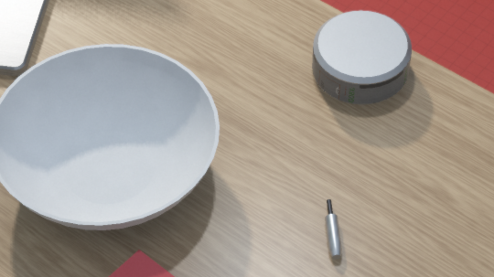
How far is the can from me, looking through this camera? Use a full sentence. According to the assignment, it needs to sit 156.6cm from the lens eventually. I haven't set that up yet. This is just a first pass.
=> In camera coordinates, the can has a depth of 115.5cm.
